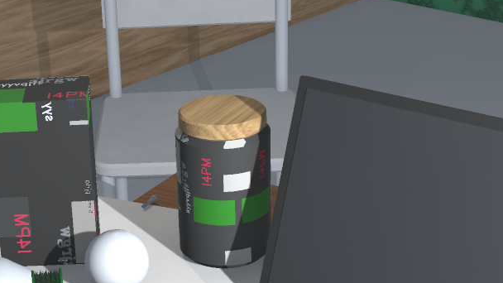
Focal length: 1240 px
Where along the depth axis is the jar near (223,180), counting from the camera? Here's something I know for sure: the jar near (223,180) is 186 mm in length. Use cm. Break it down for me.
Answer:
True size ≈ 18.6 cm (from the question)
Edges: (222, 95), (224, 267)
Apparent size = √((224 − 222)² + (267 − 95)²) = 172 px
Depth = focal length × true size ÷ apparent size = 1240 × 18.6 ÷ 172 = 134.1 cm
